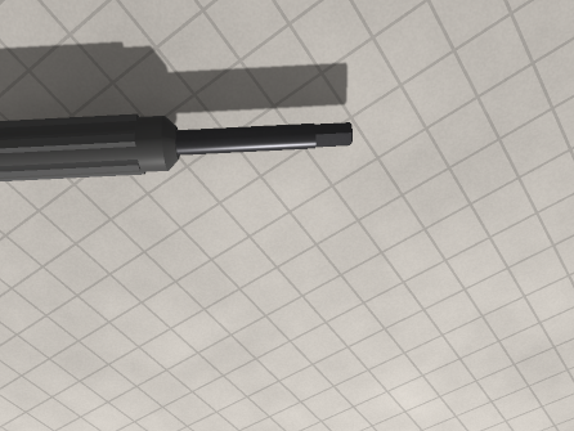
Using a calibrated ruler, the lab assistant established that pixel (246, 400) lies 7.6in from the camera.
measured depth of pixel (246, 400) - 7.6in
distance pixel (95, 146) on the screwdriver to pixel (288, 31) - 2in
